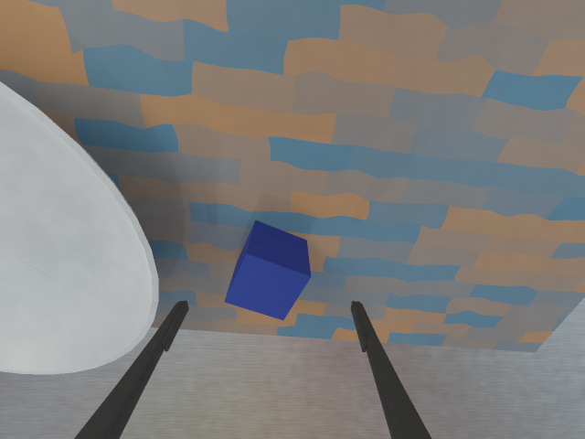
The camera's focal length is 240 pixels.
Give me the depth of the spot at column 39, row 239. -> approximately 13.2cm
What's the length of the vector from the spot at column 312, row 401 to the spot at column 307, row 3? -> approximately 28cm
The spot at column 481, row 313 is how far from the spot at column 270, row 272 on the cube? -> approximately 16cm
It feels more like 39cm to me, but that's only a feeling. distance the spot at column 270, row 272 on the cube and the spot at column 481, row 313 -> approximately 16cm
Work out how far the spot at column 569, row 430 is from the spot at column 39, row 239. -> approximately 48.8cm
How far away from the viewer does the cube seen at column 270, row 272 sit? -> approximately 11cm
